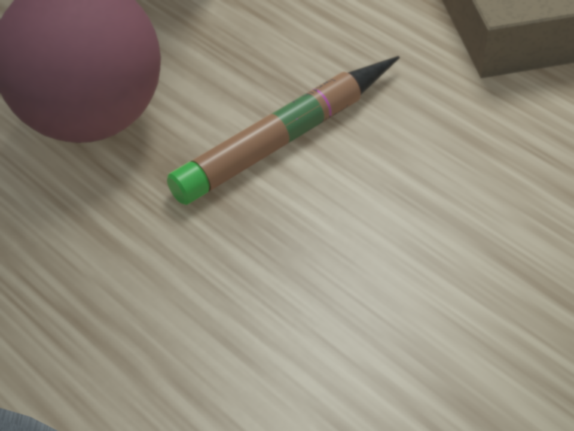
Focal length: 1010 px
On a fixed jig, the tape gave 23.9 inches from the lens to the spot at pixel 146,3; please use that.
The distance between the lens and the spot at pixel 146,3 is 23.9 inches.
